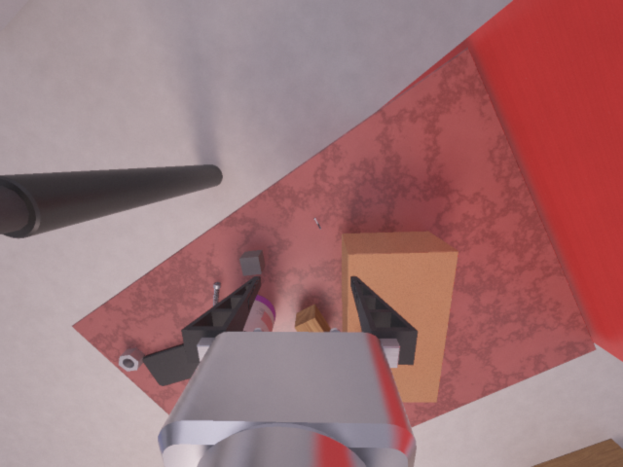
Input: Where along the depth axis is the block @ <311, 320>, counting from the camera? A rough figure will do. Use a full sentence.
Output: The depth of the block @ <311, 320> is 36 cm.
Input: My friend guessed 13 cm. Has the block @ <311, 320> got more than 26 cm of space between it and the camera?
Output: yes
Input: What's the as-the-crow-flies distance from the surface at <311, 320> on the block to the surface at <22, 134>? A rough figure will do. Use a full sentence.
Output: The Euclidean distance from the surface at <311, 320> on the block to the surface at <22, 134> measures 140 cm.
